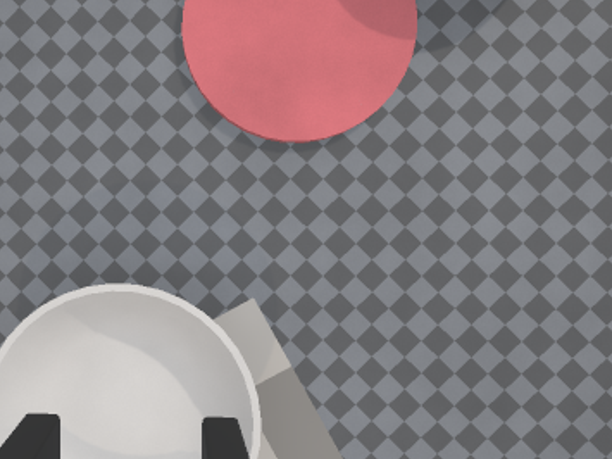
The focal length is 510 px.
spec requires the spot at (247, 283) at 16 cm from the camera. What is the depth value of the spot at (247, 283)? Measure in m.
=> 0.219
